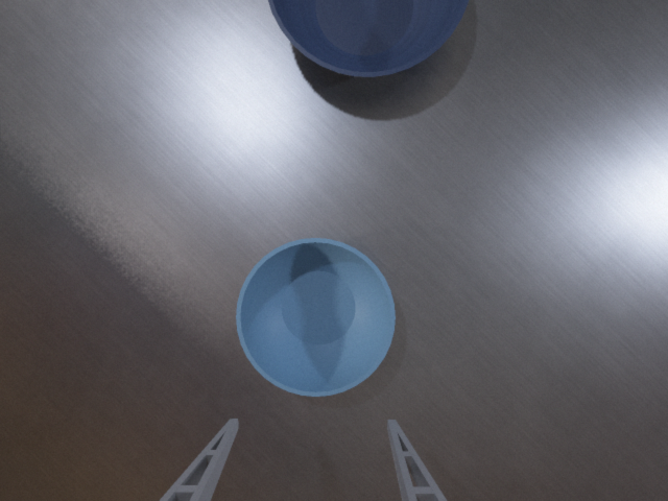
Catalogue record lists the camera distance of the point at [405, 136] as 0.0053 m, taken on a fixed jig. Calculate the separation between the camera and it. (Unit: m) About 0.258 m, going by the photo. Is 0.0053 m a typo?
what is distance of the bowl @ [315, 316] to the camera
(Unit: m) about 0.258 m
